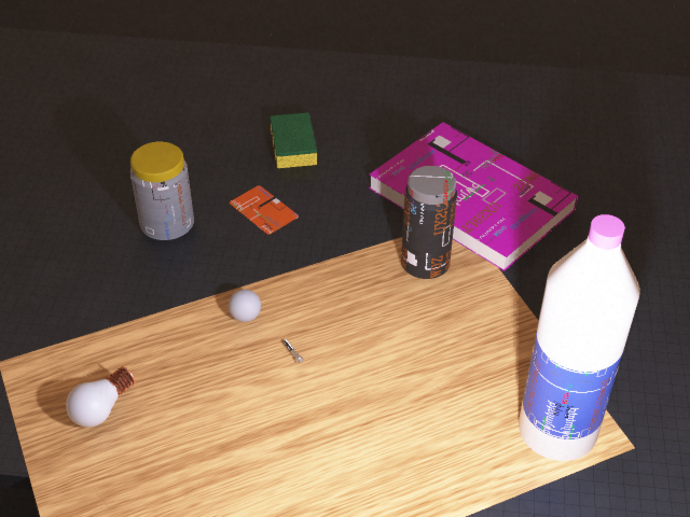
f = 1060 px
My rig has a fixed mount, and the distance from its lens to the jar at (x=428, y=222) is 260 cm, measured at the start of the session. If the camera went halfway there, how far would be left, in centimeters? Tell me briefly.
That comes to 130 cm.
